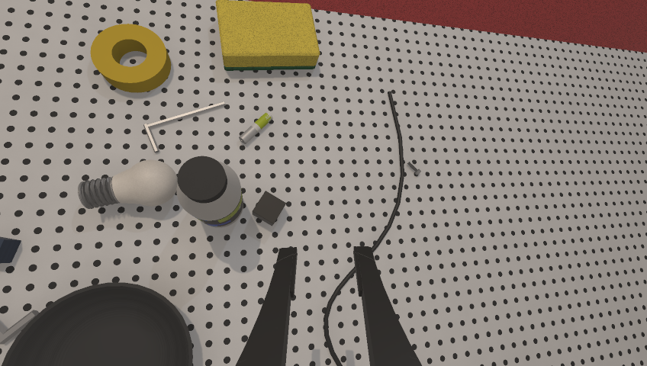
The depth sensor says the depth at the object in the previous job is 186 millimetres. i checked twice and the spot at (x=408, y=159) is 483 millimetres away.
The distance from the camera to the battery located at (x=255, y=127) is 420 millimetres.
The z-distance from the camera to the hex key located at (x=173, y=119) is 403 millimetres.
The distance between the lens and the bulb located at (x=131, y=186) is 331 millimetres.
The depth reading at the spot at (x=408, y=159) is 483 millimetres.
